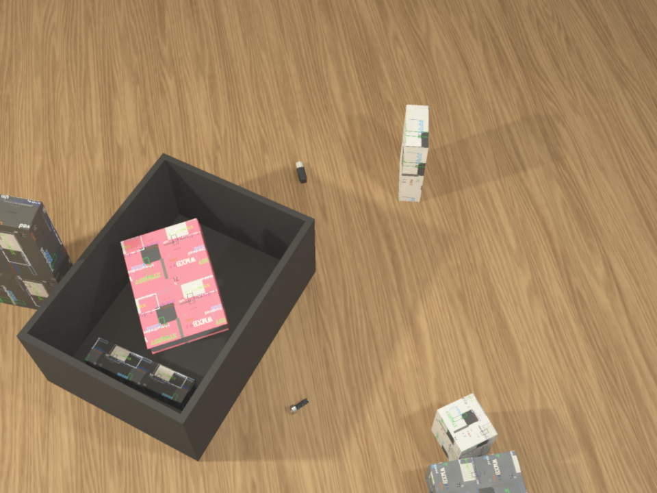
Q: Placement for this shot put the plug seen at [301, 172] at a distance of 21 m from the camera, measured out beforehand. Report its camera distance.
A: 21 m can't be right. It looks like about 1.63 m.
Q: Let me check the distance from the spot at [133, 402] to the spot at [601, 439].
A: 0.75 m
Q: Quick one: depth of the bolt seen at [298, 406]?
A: 1.37 m
